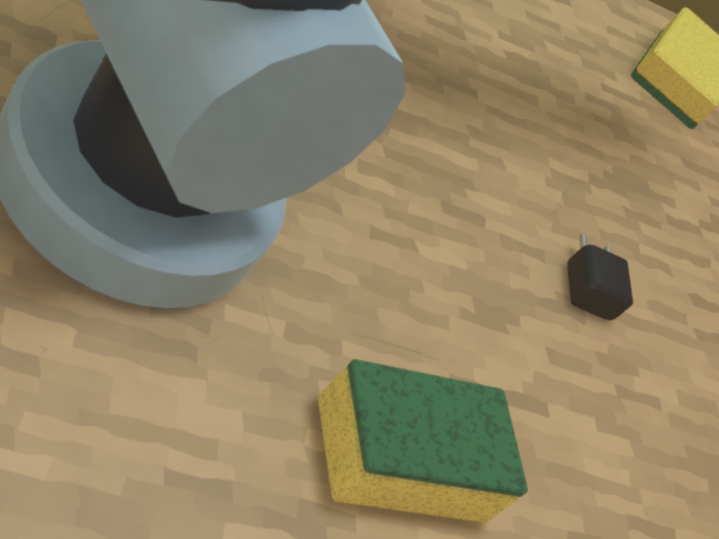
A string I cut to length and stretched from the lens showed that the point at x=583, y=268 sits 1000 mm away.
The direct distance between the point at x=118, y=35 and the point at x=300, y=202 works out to 254 mm.
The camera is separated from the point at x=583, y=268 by 1000 mm.
